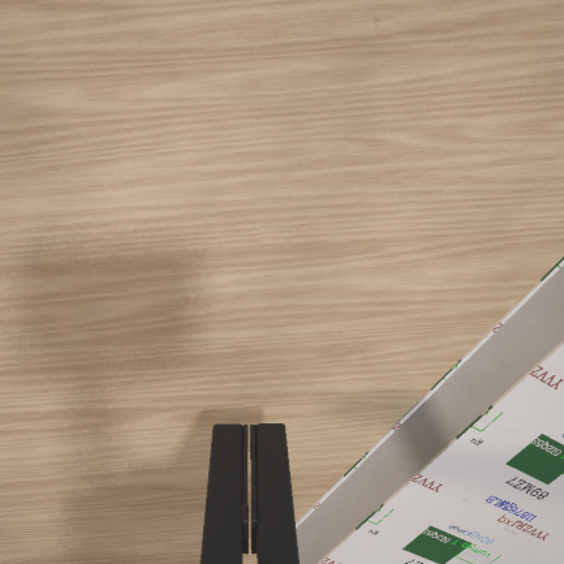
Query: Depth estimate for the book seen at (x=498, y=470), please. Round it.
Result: about 6in
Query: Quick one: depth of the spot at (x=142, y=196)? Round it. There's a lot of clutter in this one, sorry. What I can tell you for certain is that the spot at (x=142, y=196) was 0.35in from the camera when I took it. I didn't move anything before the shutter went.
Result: Roughly 5in. The 0.35in figure must have the wrong number or unit.
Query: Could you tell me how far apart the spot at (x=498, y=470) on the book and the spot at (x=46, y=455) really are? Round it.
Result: about 7in
